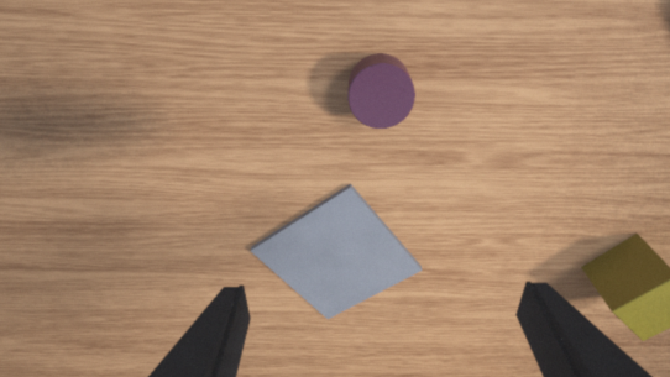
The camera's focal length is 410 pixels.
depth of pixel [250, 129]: 0.25 m
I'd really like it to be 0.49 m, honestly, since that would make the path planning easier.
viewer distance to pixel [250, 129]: 0.25 m
